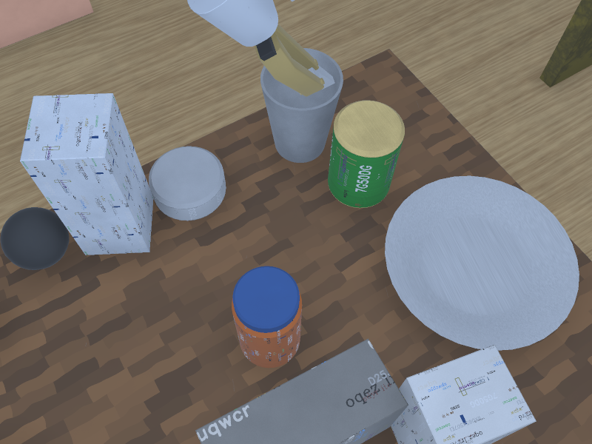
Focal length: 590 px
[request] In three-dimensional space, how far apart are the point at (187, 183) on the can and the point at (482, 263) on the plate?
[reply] Somewhere around 13.4 in.
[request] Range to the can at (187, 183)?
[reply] 25.8 in or so.
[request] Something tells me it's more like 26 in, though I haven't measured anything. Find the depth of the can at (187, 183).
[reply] Estimated at 25.8 in.
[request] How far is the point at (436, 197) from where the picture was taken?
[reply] I'd say 26.5 in.
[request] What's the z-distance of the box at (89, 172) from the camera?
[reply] Depth: 20.1 in.
